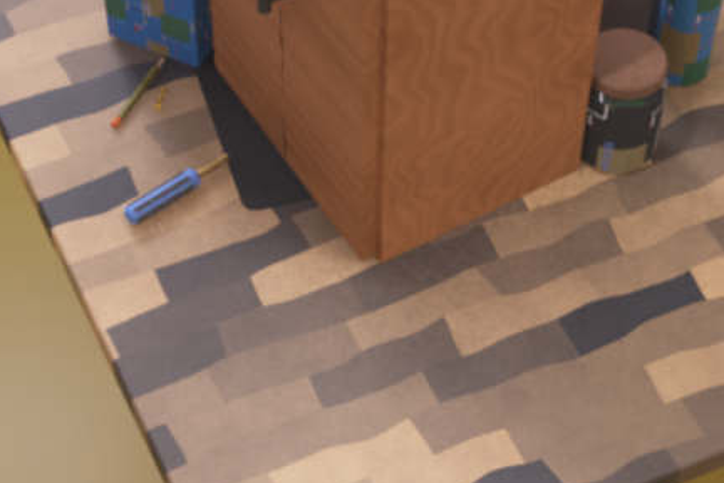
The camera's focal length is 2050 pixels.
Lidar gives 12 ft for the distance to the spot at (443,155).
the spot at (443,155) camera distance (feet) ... 12
